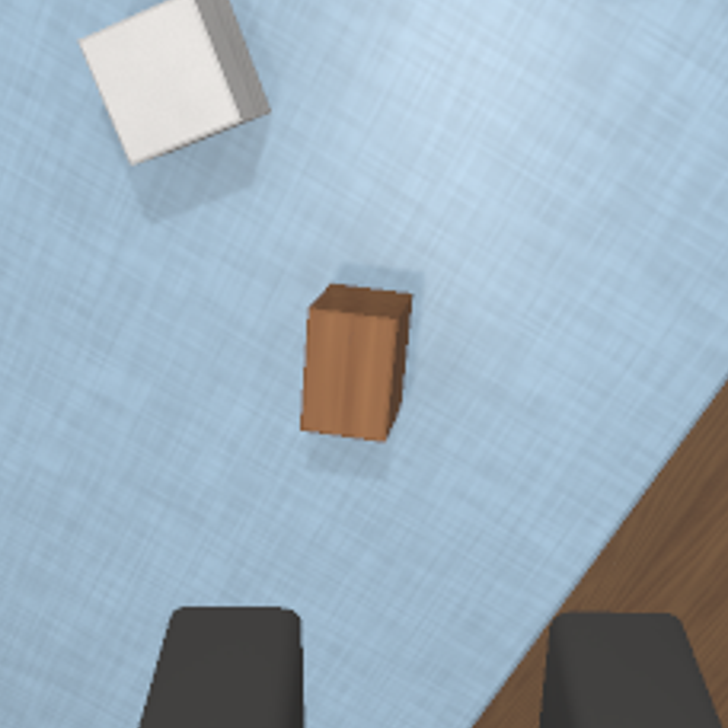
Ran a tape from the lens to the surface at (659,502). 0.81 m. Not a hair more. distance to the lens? The distance from the camera to the surface at (659,502) is 0.81 m.
